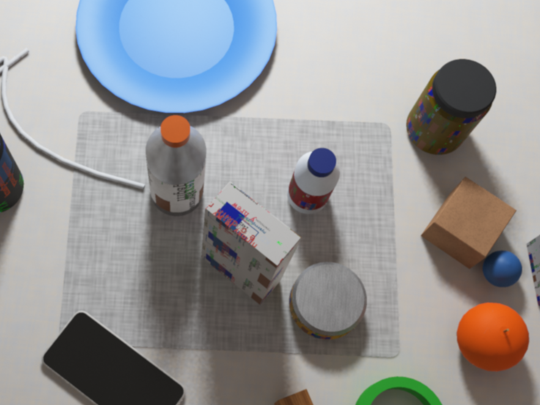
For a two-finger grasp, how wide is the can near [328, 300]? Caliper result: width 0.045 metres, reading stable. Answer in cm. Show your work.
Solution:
Real size ≈ 4.5 cm (from the question)
So the width is 4.5 cm.
